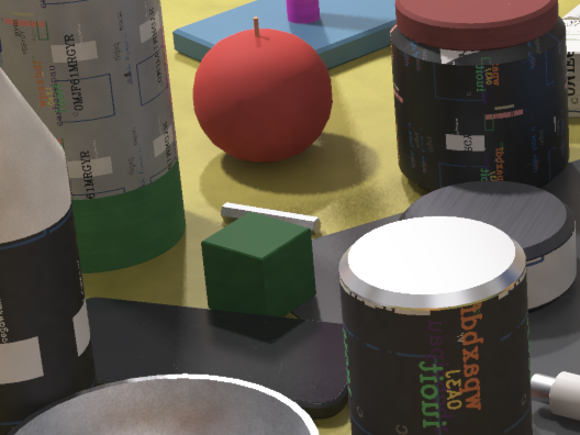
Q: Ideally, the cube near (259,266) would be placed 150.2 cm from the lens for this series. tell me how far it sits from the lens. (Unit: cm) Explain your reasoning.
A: Real size ≈ 5.1 cm
Endpoints: (204, 270), (312, 260)
Size in pixels = √((312 - 204)² + (270 - 260)²) = 108 px
Focal length ≈ 2440 px
Distance = focal length × real size / size in pixels = 2440 × 5.1 / 108 = 115.2 cm
